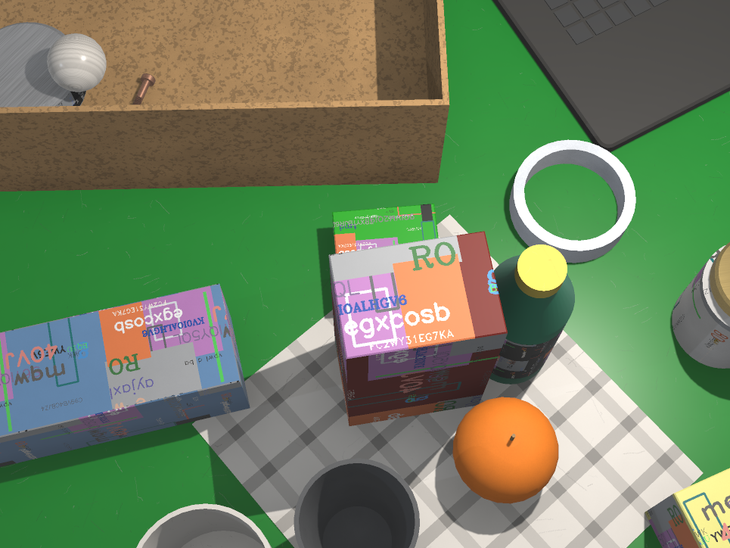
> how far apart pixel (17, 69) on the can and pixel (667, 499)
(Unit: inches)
22.4 inches
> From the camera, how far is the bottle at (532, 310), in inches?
26.4 inches
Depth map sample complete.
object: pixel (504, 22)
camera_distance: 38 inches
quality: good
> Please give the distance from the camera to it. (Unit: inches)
38 inches
